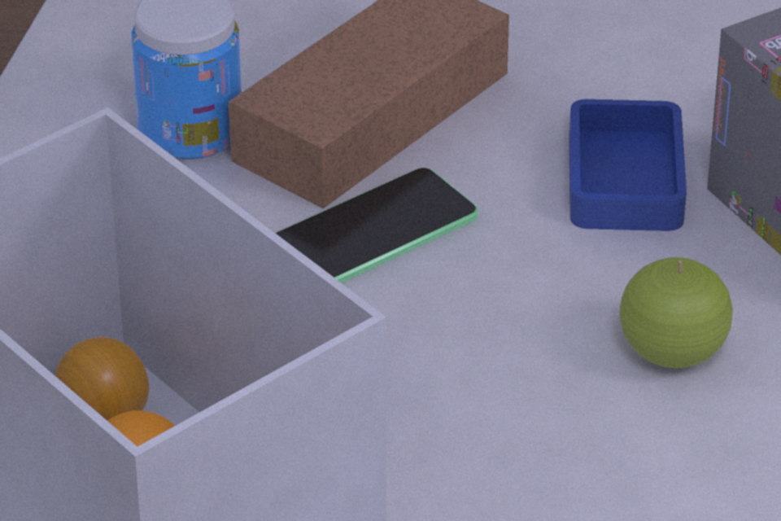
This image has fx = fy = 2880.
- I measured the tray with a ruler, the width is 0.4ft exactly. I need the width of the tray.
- 0.4ft.
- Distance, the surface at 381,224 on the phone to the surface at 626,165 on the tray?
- 0.9ft.
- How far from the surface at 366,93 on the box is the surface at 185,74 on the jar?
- 0.6ft.
